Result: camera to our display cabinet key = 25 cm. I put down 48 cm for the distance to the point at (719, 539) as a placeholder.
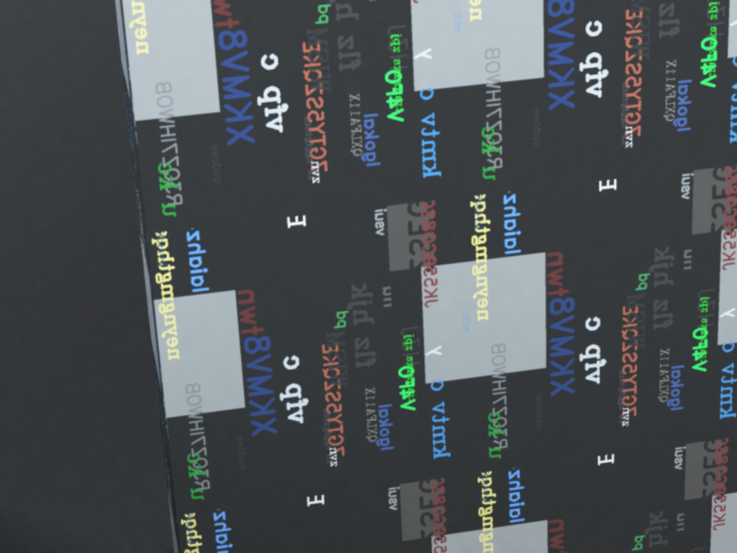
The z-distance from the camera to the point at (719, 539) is 53.6 cm.
